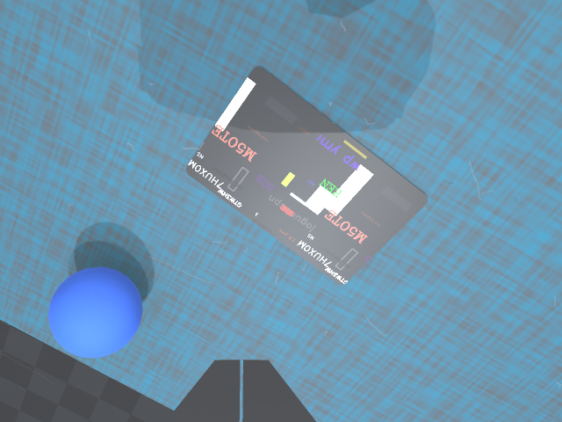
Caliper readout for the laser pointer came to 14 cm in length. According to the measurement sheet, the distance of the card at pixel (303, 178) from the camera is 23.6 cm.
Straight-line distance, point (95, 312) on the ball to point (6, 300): 10.7 cm.
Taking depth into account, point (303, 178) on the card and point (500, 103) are 9.8 cm apart.
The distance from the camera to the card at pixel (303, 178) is 23.6 cm.
